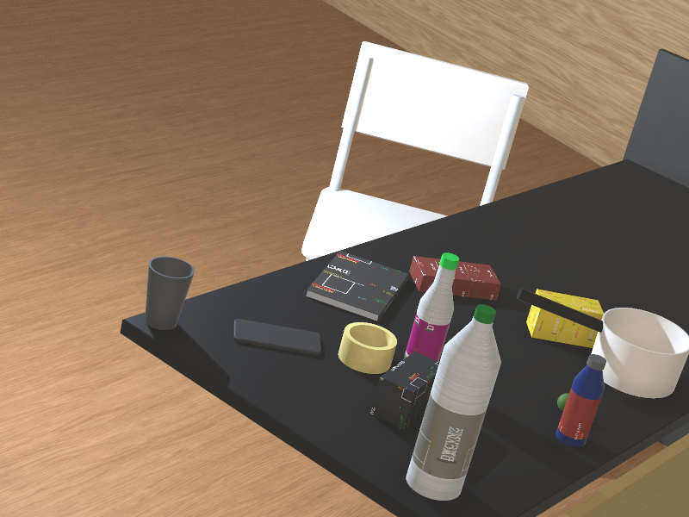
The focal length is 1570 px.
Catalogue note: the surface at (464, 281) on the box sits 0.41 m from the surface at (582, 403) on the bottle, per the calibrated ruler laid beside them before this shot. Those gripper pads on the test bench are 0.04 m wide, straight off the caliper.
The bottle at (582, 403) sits 2.07 m from the camera.
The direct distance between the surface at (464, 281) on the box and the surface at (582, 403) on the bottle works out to 0.41 m.
